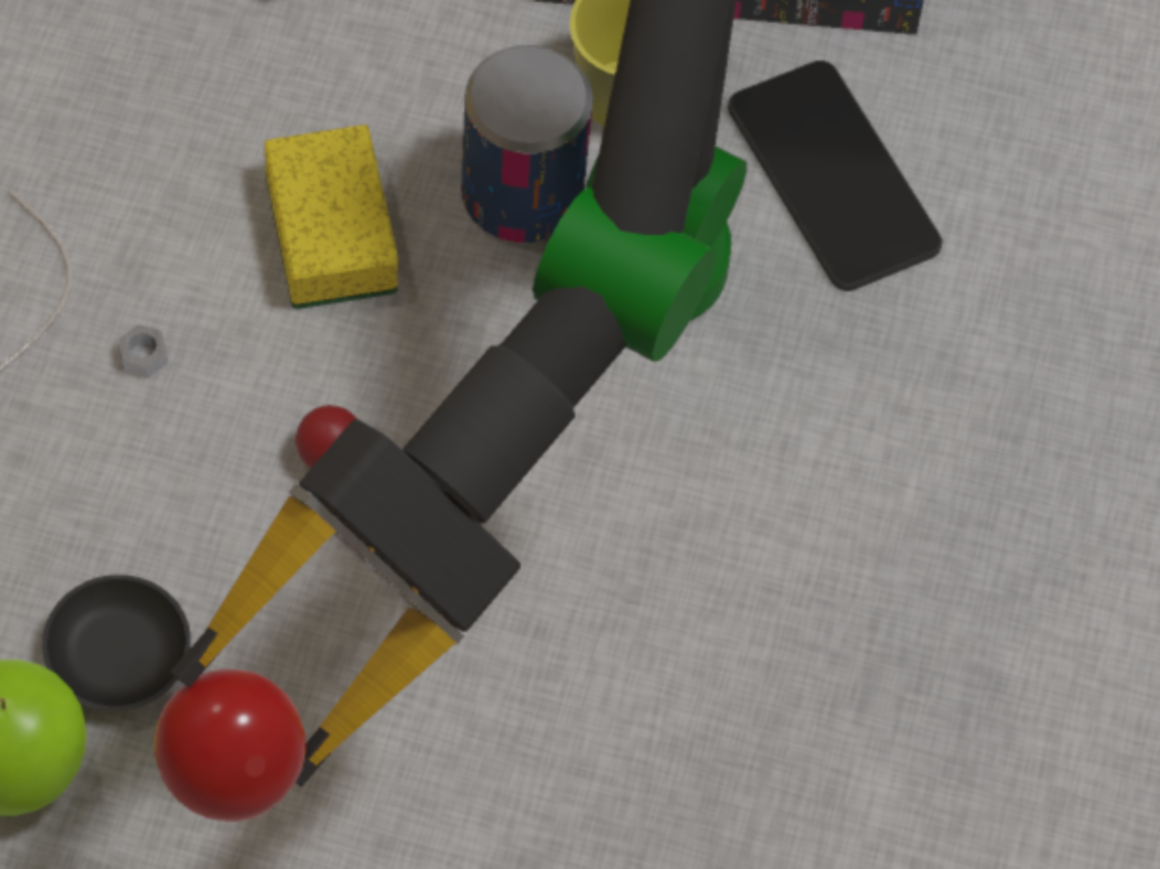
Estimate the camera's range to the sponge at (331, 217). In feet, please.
7.7 ft.
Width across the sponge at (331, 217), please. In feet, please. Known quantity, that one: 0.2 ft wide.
0.2 ft.
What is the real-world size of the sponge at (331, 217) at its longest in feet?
0.3 ft.
